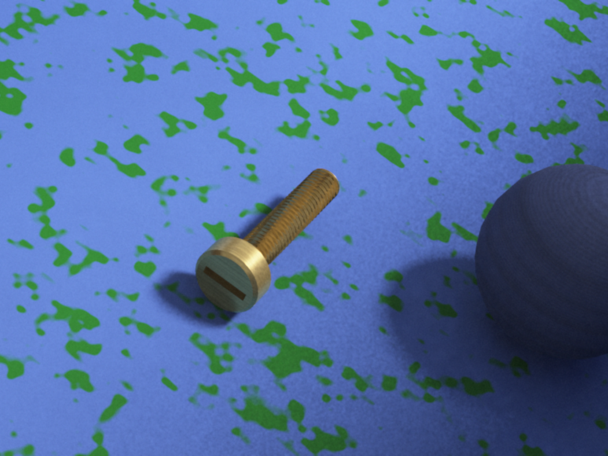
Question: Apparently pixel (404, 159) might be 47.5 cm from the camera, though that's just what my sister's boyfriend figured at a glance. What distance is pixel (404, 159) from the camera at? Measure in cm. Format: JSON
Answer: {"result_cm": 45.3}

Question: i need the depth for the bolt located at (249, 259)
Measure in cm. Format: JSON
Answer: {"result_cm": 38.9}

